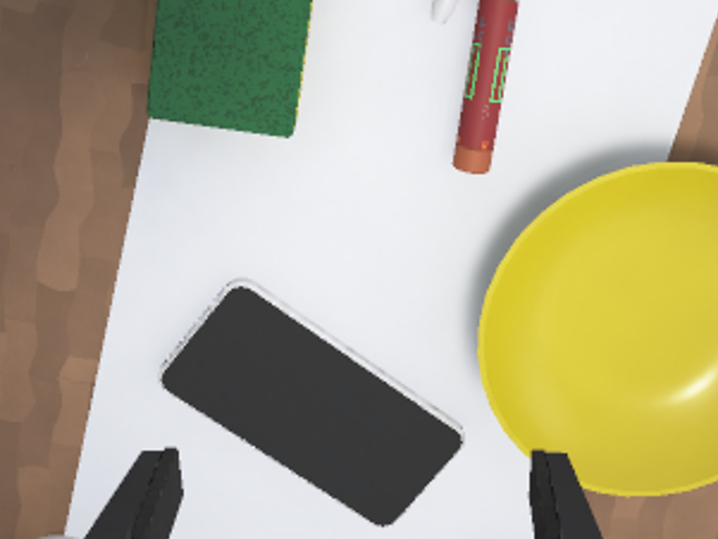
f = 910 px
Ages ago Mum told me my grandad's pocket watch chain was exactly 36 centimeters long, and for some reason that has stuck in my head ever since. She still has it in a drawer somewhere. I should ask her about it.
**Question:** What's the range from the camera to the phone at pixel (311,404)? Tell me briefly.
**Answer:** Roughly 48.5 centimeters from the viewpoint.

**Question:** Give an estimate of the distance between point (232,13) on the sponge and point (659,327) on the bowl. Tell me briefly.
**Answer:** roughly 27.1 centimeters

